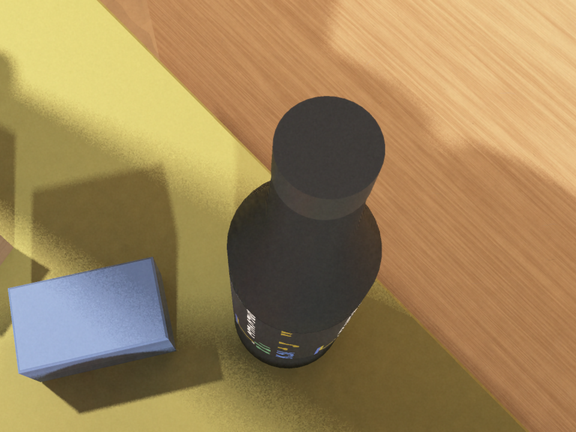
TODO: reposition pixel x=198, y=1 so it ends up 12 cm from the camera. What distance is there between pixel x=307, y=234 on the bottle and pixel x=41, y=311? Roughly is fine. 20 cm
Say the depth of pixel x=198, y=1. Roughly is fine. 74 cm
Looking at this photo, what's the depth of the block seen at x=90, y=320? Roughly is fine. 36 cm
